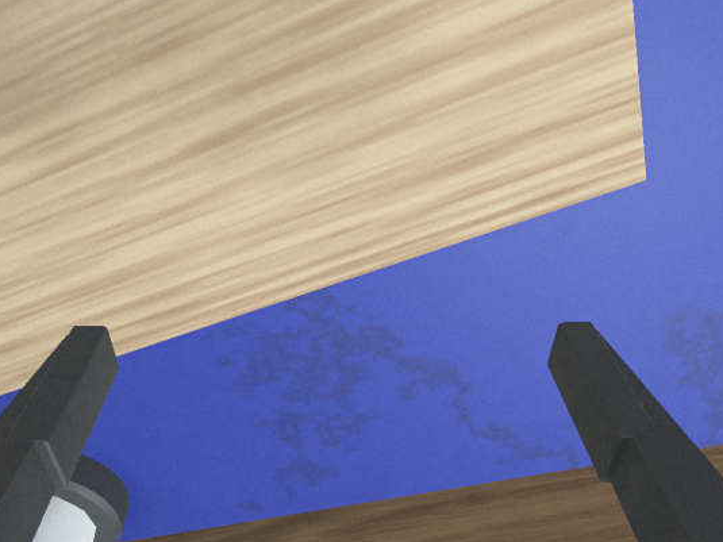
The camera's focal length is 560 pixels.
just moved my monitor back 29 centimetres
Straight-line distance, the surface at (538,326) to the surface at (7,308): 24 centimetres.
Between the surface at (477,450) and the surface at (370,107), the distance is 21 centimetres.
